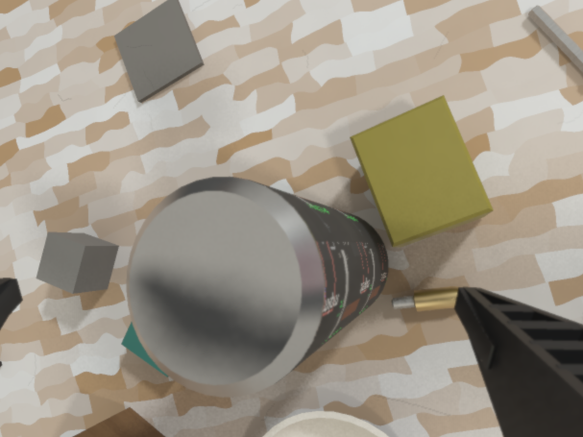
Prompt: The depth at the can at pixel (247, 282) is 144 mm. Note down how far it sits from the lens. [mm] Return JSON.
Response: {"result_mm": 144}

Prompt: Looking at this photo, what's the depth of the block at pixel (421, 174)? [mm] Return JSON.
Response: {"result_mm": 246}

